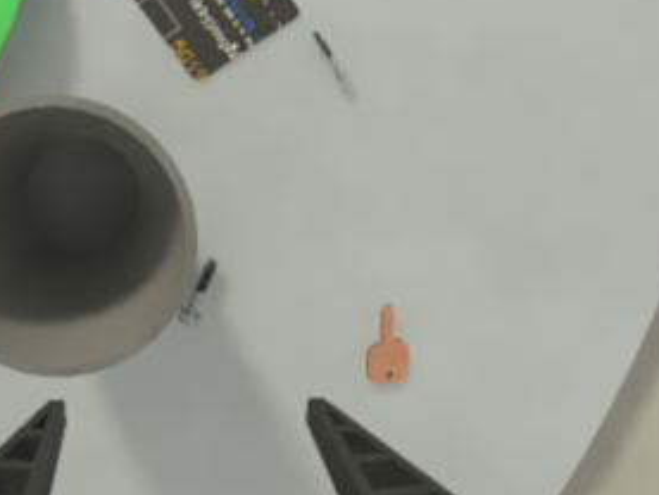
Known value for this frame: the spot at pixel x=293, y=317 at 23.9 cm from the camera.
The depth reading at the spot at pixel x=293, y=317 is 23.9 cm.
